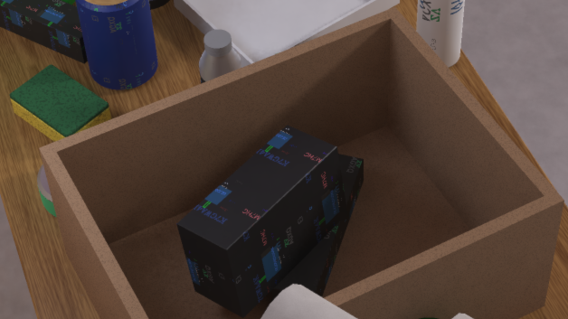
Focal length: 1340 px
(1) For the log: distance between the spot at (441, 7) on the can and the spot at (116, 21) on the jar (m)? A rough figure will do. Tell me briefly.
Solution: About 0.36 m apart.
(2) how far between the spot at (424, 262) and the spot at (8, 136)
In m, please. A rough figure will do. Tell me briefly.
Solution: Looks like 0.57 m.
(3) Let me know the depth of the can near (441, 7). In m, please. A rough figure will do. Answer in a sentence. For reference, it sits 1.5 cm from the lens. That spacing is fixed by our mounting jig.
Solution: It looks closer to 1.5 m, so I'd double-check that 1.5 cm.
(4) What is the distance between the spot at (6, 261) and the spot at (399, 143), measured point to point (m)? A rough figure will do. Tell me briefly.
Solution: About 0.98 m apart.
